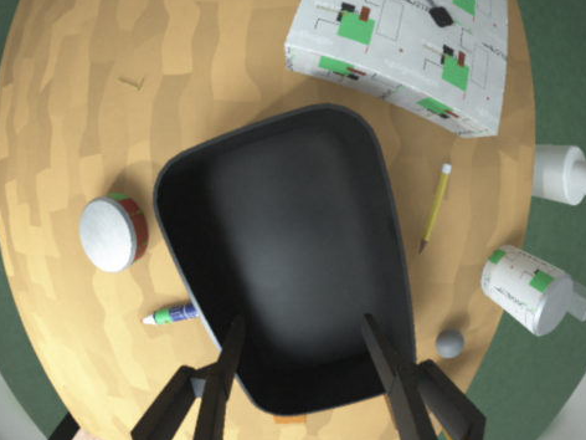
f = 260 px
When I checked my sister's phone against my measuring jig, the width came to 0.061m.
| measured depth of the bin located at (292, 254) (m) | 0.26 |
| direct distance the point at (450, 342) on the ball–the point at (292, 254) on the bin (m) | 0.222 |
